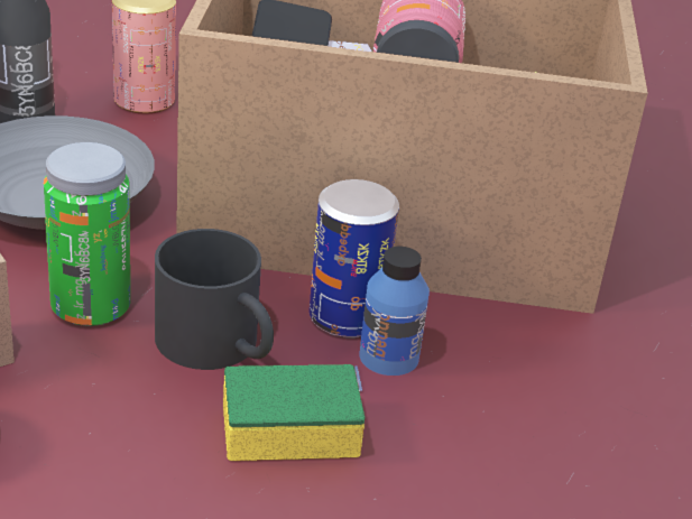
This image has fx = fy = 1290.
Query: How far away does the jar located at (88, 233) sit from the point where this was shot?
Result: The jar located at (88, 233) is at a depth of 101.7 cm.
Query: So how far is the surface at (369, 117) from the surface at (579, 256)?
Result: Going straight from the surface at (369, 117) to the surface at (579, 256) covers 22.3 cm.
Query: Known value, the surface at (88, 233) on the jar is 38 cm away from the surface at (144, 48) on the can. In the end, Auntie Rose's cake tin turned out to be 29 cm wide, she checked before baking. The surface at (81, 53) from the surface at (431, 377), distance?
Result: From the surface at (81, 53) to the surface at (431, 377) it is 66.8 cm.
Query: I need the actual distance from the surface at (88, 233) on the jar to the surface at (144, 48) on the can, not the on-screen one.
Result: As the crow flies, the surface at (88, 233) on the jar to the surface at (144, 48) on the can is 38 cm.
